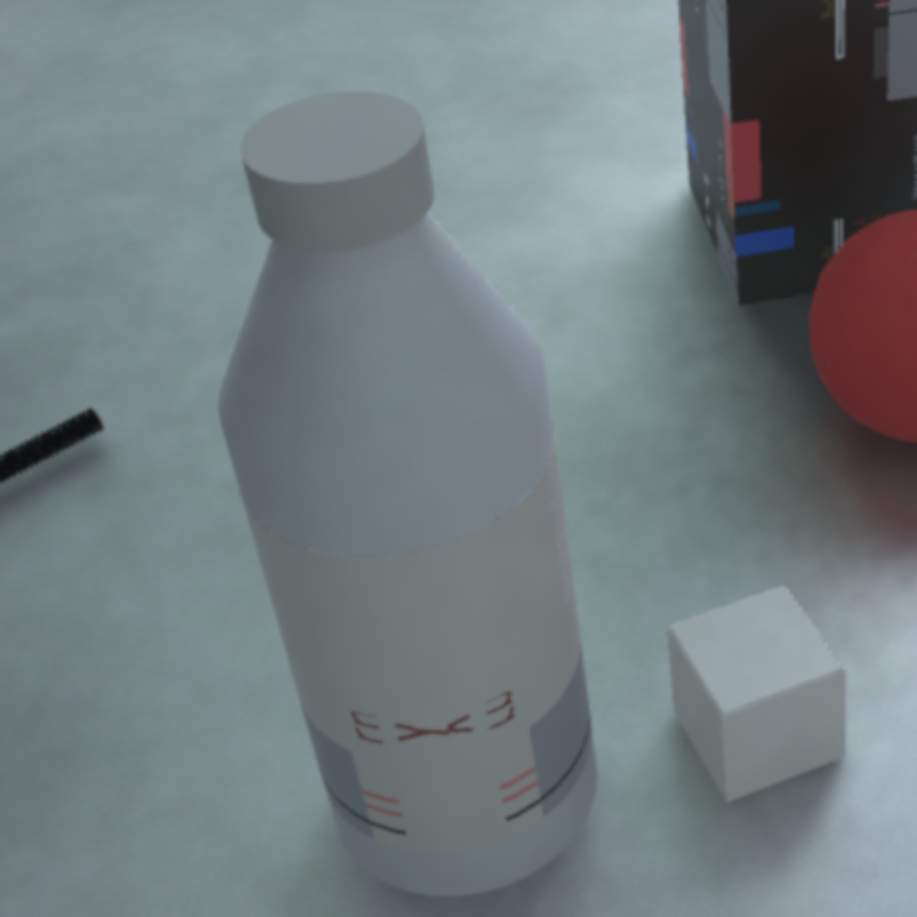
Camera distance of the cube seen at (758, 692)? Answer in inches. 14.3 in
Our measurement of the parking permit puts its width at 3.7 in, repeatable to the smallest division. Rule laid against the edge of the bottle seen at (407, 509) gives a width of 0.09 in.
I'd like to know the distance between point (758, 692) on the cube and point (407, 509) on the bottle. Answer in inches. 4.1 in
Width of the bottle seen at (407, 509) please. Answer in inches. I think there's been a mix-up: it looks like 2.2 in, not 0.09 in.
